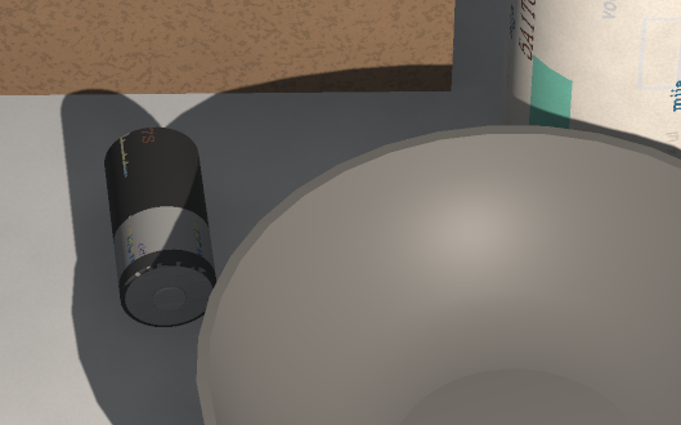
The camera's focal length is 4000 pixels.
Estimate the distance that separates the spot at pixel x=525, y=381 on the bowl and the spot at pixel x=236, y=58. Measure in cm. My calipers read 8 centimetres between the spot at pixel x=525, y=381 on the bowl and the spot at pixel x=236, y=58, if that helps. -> I get 8 centimetres.
